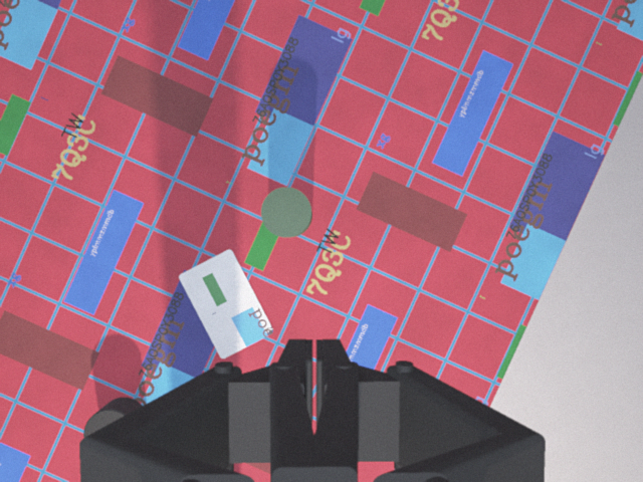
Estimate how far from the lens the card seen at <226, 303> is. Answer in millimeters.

400

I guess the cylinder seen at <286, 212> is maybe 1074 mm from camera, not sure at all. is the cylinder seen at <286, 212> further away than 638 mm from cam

Nope.

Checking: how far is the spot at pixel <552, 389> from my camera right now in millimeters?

1300

